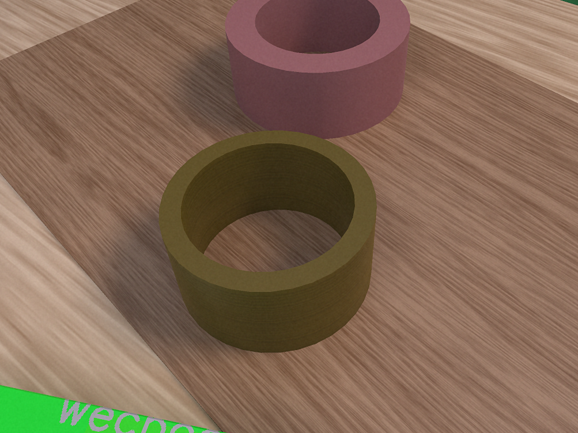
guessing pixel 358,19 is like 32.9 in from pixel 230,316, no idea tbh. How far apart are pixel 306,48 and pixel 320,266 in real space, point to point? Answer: 9 in.
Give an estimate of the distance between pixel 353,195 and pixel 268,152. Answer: 2 in.
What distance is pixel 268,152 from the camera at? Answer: 11.4 in.
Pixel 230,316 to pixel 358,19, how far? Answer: 9.1 in.
